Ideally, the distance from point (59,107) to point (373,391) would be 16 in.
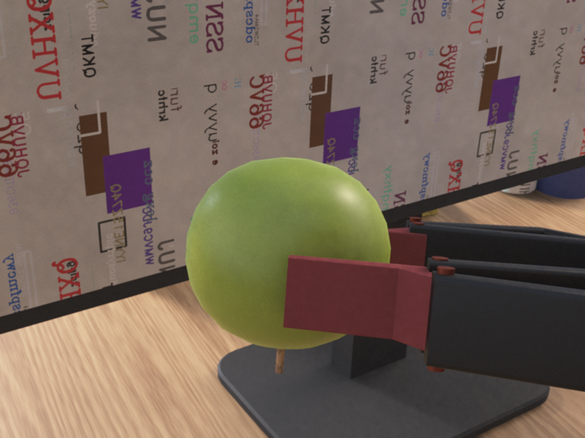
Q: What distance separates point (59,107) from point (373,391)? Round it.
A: 13 in.
